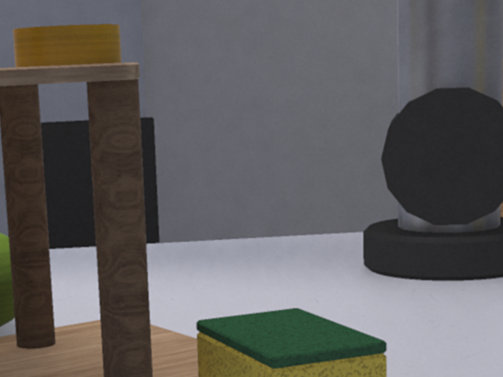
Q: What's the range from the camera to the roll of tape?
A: 22.3 inches
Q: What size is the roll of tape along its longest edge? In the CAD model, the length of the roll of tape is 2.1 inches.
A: 2.1 inches
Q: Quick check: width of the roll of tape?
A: 0.7 inches
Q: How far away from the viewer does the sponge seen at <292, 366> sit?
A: 22.4 inches
